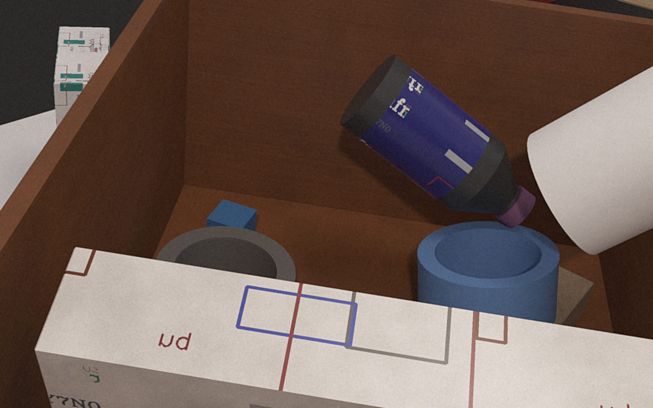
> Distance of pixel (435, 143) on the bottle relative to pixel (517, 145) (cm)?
They're about 16 cm apart.
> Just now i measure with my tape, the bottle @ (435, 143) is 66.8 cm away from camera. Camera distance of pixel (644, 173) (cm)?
The depth is 56.9 cm.
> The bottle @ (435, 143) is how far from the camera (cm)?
According to the information above, 66.8 cm.
